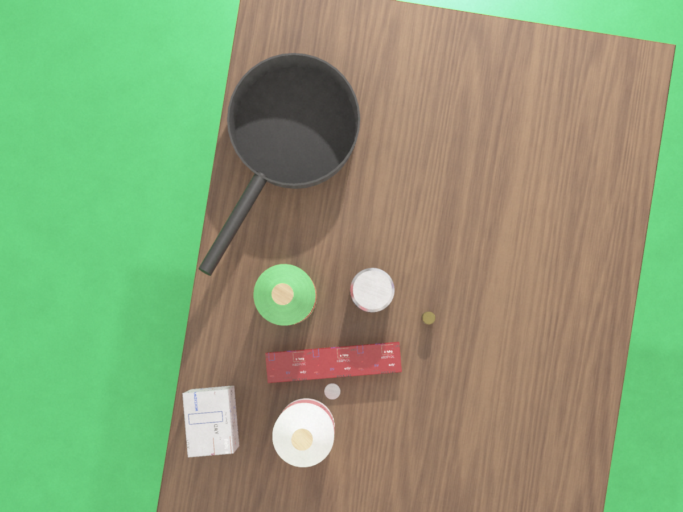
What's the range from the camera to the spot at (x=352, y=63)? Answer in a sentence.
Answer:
The camera sees the spot at (x=352, y=63) at a depth of 9.7 ft.
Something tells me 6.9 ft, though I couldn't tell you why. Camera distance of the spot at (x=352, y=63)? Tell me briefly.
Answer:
The camera depth at the spot at (x=352, y=63) is 9.7 ft.
